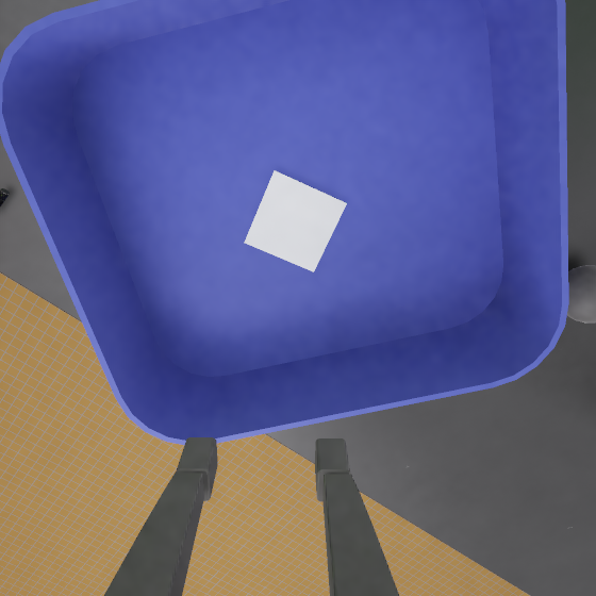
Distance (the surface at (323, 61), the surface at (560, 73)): 14 cm
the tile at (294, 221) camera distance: 33 cm
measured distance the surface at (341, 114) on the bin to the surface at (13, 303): 106 cm
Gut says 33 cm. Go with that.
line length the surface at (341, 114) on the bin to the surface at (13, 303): 106 cm
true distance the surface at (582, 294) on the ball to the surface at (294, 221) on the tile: 21 cm
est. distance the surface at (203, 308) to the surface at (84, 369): 94 cm
